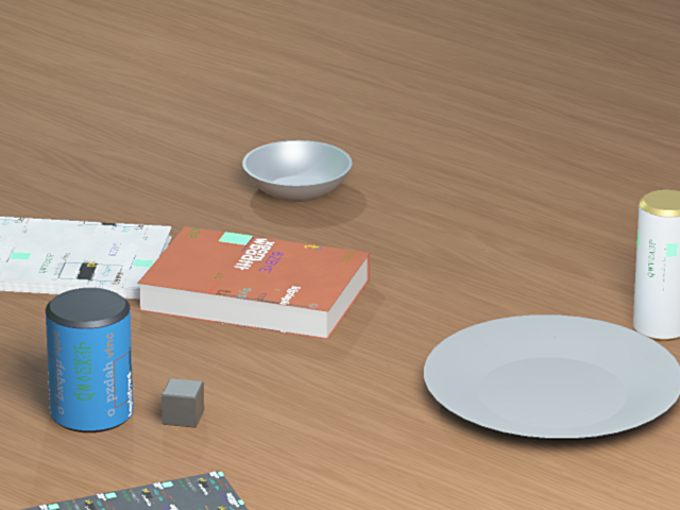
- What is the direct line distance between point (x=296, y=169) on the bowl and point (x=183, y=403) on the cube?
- about 0.54 m
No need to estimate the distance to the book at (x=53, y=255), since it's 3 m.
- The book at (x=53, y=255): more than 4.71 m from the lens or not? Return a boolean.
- false
